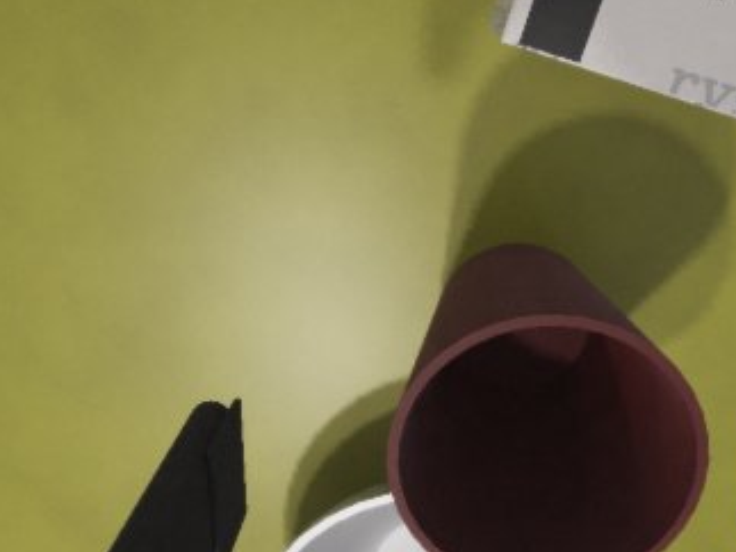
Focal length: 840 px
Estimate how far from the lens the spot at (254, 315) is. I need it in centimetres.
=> Approx. 32.1 centimeters.
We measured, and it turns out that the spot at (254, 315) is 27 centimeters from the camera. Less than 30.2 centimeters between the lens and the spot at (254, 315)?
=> Yes.
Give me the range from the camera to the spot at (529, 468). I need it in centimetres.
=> Approx. 23.4 centimeters.
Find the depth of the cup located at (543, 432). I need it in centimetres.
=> Approx. 24.6 centimeters.
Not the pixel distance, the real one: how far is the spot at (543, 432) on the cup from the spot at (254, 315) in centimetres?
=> Approx. 9.6 centimeters.
